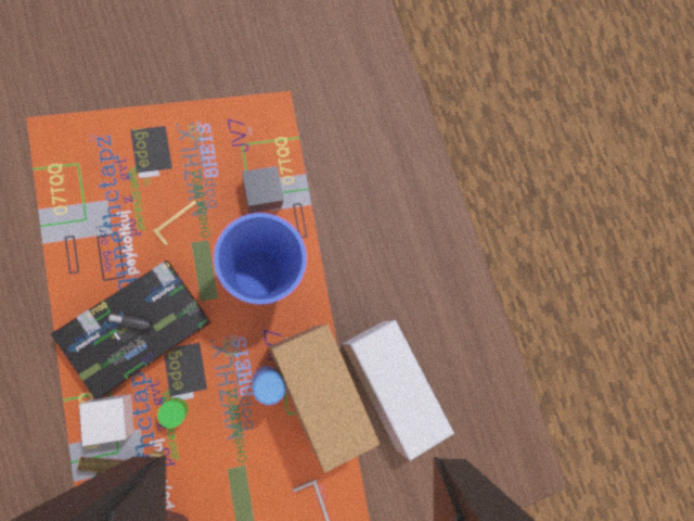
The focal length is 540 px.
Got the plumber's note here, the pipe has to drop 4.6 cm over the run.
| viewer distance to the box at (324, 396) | 40.8 cm. |
